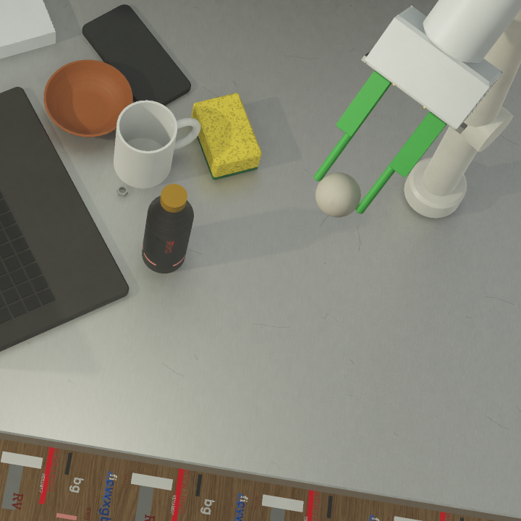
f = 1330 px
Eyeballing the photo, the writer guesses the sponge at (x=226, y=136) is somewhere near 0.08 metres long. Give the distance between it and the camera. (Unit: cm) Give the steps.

Physical size ~ 10.1 cm
Opposite edges: (212, 99), (239, 173)
Size in the image = sqrt((239 - 212)**2 + (173 - 99)**2) = 79 px
Distance = focal length * physical size / size in the image = 1330 * 10.1 / 79 = 170.0 cm
